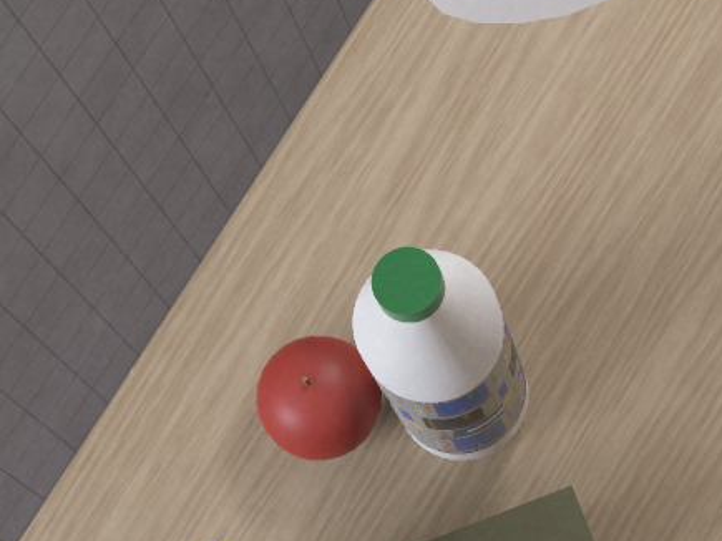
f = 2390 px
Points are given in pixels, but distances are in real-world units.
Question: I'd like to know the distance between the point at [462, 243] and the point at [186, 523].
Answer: 20 cm.

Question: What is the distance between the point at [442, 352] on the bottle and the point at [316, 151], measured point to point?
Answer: 24 cm.

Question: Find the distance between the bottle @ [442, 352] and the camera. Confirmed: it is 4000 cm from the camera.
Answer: I think there's been a mix-up: it looks like 104 cm, not 4000 cm.

